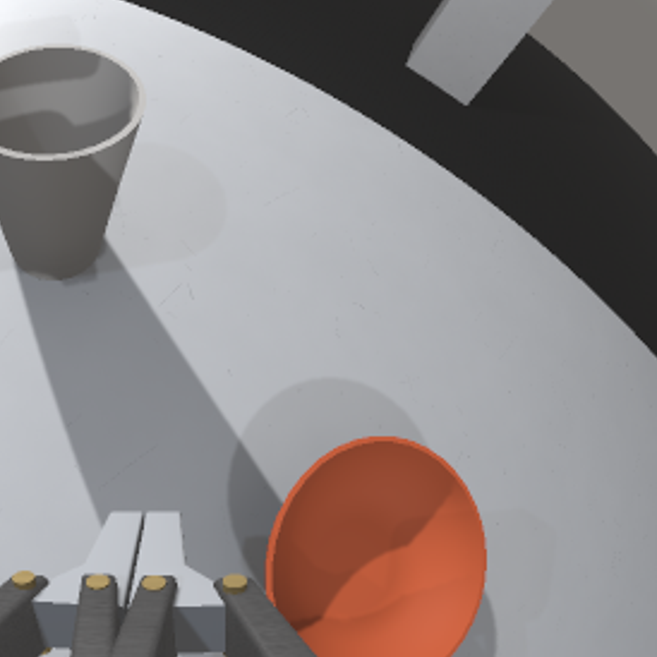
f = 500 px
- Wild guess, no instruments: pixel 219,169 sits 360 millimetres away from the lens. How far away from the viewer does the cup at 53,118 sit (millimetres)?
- 209 millimetres
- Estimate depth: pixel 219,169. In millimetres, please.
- 330 millimetres
